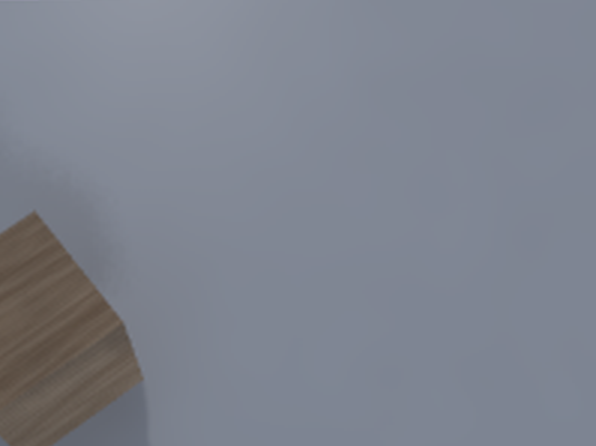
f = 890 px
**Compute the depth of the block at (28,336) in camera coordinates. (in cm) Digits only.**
24.4

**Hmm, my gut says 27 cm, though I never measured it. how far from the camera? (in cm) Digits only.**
24.4

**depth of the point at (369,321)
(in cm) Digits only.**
30.3

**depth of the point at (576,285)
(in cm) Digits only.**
31.2

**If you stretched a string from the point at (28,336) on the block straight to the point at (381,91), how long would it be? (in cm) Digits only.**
17

